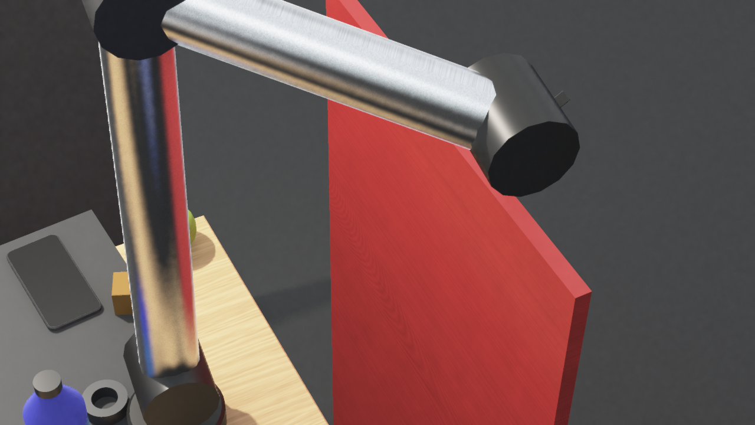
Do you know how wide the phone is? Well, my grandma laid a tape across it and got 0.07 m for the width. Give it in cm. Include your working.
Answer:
Real size ≈ 7.0 cm (your figure)
There's nothing to calculate: the width is 7.0 cm.
